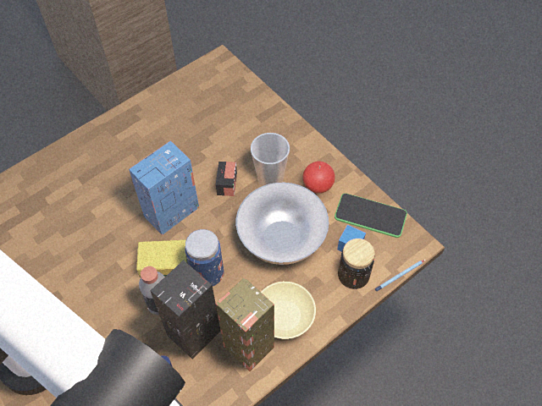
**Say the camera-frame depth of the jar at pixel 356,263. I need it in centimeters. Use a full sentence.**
The jar at pixel 356,263 sits 124.3 cm from the camera.

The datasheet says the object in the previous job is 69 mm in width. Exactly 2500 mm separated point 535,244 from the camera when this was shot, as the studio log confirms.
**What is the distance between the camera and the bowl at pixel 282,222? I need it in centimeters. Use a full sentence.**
Along the camera's viewing axis, the bowl at pixel 282,222 is 145.2 cm out.

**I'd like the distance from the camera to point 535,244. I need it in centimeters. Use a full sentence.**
Relative to the camera, point 535,244 sits at a depth of 250 cm.

